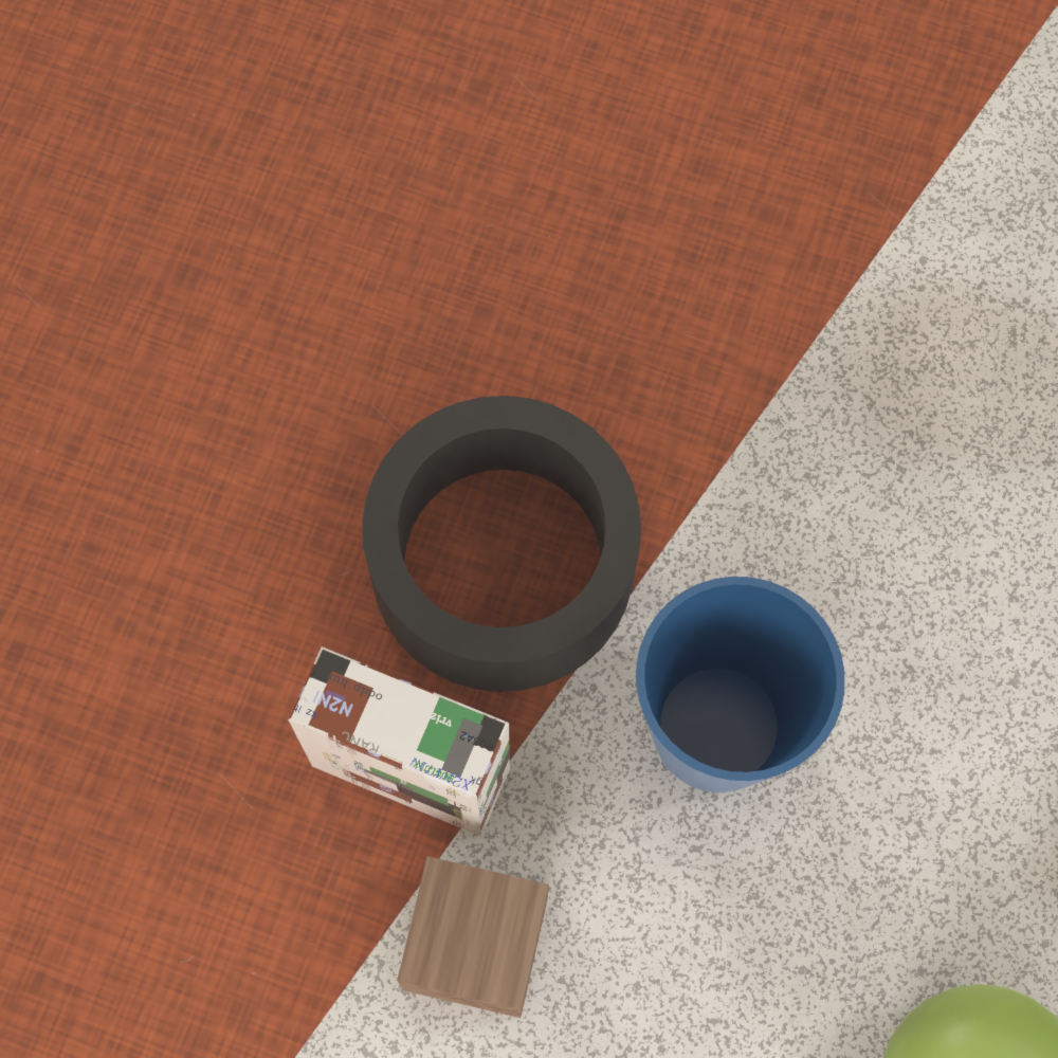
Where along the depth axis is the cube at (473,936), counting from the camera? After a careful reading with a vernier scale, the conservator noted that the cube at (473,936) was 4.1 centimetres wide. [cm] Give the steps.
Real span = 4.1 cm, as given
Opposite edges: (411, 922), (535, 951)
Apparent span = √((535 - 411)² + (951 - 922)²) = 127 px
Focal length ≈ 2100 px
Distance from the camera = focal length × real span / apparent span = 2100 × 4.1 / 127 = 67.8 cm
